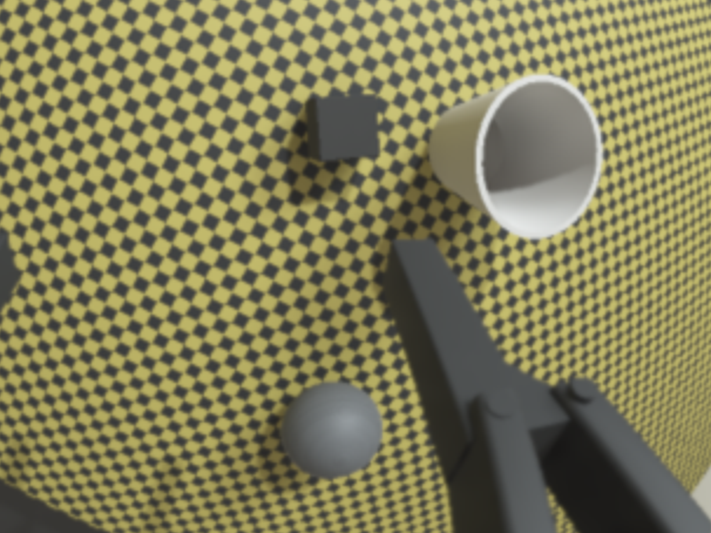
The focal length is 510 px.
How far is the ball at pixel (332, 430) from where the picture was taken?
Roughly 0.279 meters from the viewpoint.
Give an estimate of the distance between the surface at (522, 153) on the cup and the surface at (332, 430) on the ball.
0.197 meters or so.
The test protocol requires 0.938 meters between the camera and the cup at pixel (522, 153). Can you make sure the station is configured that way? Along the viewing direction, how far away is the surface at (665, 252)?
I'd say 0.391 meters.
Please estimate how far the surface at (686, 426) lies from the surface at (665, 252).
About 0.234 meters.
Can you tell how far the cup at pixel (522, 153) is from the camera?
Its depth is about 0.301 meters.
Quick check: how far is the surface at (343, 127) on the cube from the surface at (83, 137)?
My estimate is 0.149 meters.
